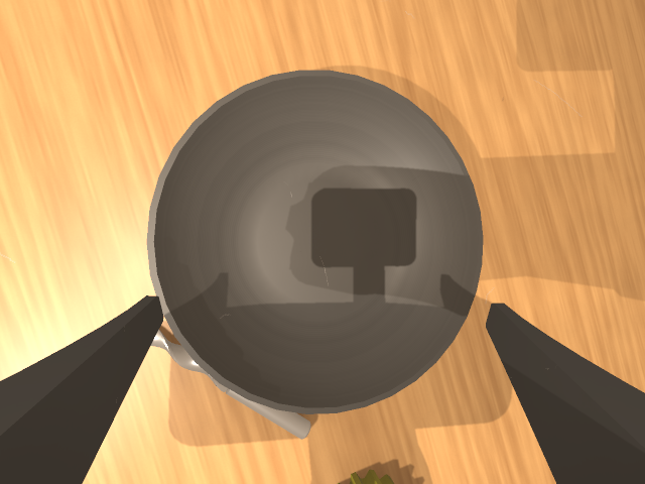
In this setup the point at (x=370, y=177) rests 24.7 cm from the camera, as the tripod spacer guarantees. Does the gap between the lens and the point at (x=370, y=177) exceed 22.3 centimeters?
Yes.
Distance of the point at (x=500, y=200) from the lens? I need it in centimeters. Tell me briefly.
27.7 centimeters from the camera.
